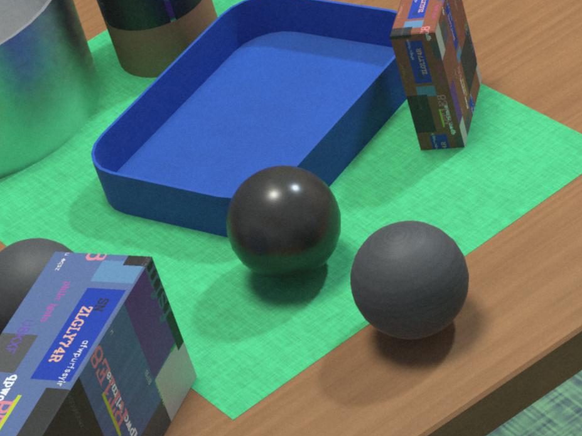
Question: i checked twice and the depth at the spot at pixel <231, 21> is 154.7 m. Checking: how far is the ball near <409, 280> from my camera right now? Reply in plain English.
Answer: Looks like 123 centimeters.

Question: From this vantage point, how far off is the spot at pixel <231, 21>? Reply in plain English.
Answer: It looks closer to 154.7 centimeters, so I'd double-check that 154.7 m.

